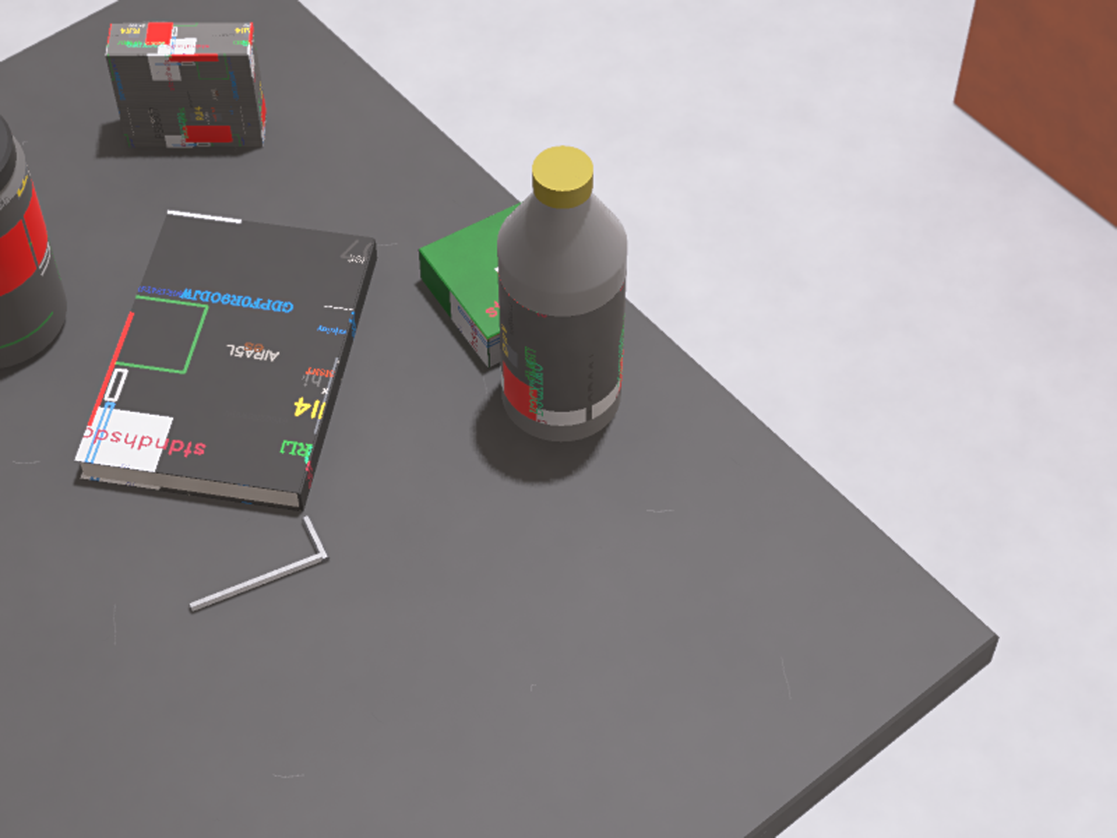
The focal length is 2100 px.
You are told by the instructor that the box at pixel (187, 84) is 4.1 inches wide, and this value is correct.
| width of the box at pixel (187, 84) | 4.1 inches |
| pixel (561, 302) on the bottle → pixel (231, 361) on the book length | 10 inches |
